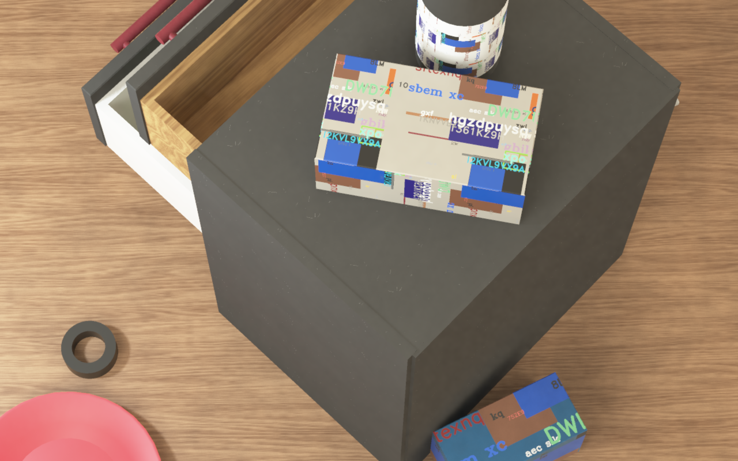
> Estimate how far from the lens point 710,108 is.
2.09 metres
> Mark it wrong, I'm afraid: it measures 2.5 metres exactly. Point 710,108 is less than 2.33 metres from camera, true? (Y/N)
N
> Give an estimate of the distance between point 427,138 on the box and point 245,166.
0.19 metres
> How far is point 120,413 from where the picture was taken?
2.34 metres
